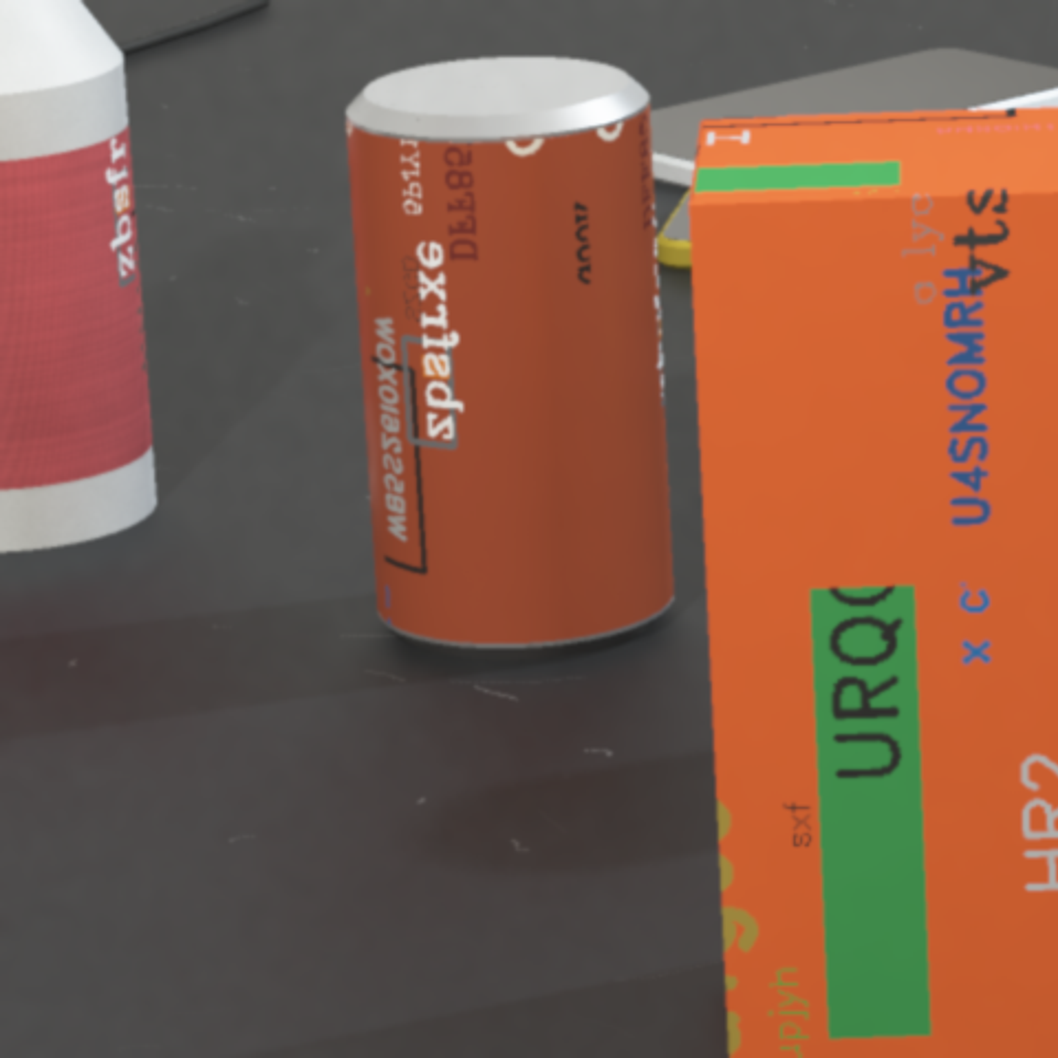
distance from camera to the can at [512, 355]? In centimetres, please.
approx. 126.4 cm
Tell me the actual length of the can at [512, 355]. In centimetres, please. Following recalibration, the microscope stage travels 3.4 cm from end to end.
approx. 13.3 cm
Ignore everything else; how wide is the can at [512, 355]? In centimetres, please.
approx. 6.5 cm
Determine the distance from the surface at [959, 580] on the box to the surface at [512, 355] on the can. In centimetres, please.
approx. 26.3 cm
